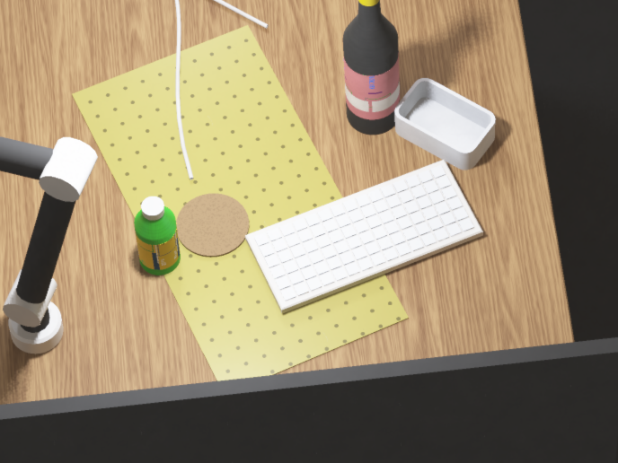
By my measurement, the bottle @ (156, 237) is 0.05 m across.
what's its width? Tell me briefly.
0.05 m wide.
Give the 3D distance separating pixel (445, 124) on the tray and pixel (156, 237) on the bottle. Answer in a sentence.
It comes to 0.43 m.
